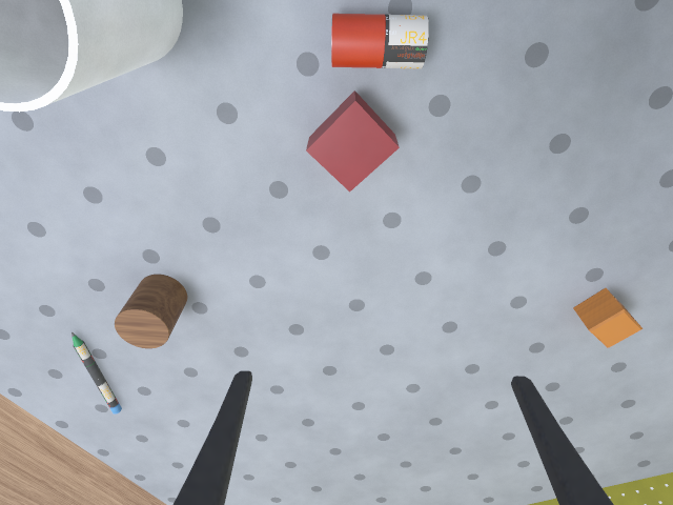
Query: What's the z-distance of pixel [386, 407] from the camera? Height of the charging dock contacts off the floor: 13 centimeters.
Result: Somewhere near 41.5 centimeters.
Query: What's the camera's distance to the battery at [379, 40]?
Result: Approximately 21.2 centimeters.
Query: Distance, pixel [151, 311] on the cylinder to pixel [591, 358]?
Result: ~37.4 centimeters
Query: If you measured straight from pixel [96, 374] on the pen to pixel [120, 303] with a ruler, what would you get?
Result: Around 9.1 centimeters.
